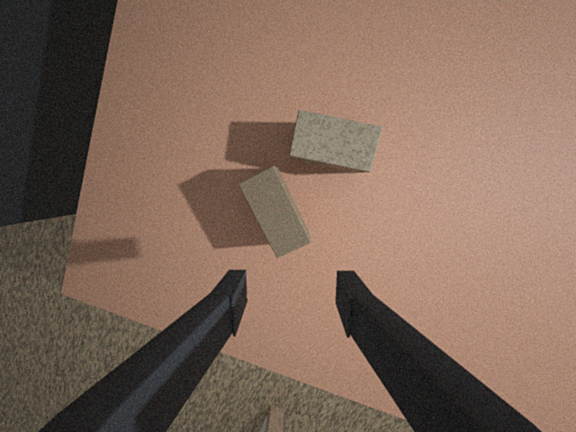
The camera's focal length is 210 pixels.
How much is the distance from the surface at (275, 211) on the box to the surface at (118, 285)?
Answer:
Approx. 260 millimetres.
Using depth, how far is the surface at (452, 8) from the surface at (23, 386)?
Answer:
Approx. 2582 millimetres.
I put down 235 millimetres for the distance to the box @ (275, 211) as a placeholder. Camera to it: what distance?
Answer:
Approx. 218 millimetres.
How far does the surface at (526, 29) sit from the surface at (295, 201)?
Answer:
Approx. 303 millimetres.
